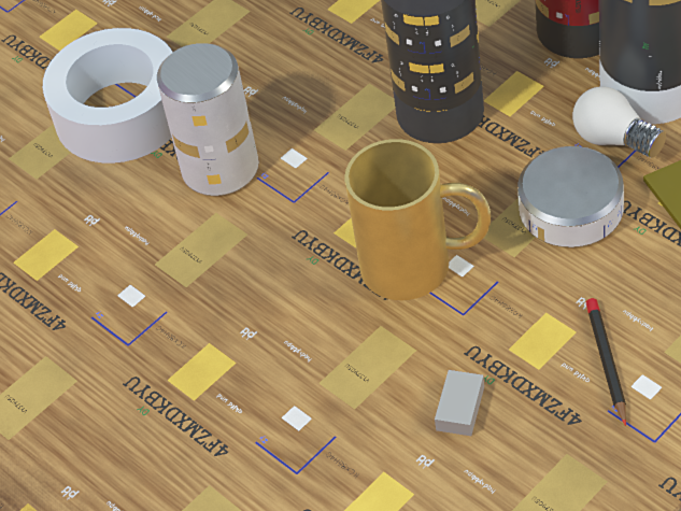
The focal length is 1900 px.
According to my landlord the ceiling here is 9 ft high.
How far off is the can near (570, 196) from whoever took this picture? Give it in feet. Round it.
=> 5 ft
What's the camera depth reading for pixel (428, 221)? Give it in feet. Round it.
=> 5 ft
